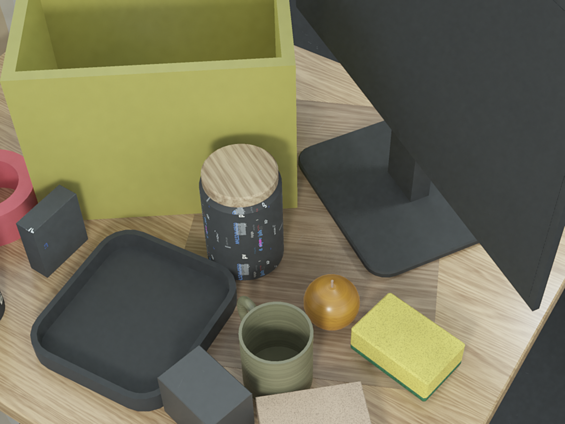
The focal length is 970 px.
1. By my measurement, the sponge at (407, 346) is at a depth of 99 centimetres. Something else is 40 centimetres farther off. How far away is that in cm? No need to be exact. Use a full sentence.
That comes to 139 centimetres.
